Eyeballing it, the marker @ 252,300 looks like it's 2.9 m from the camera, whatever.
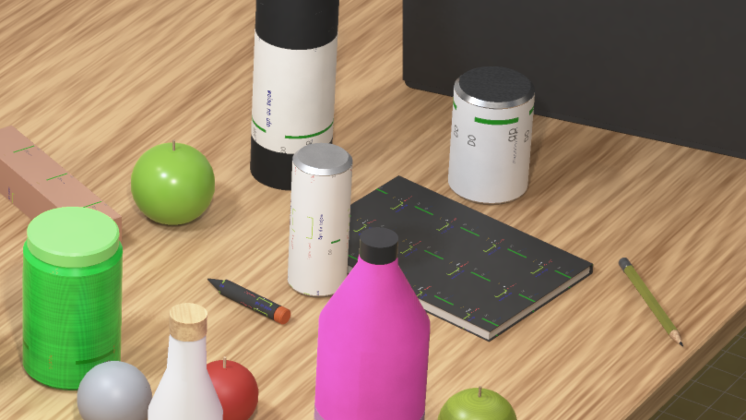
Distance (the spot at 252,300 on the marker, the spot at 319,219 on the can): 0.09 m
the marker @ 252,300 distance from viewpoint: 3.85 m
